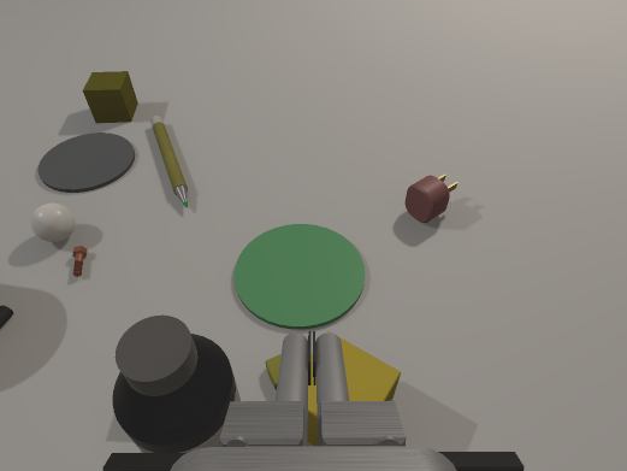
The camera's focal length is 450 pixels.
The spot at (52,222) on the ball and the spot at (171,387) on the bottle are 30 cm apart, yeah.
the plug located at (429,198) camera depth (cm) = 46.1
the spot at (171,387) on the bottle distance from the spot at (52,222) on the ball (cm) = 30
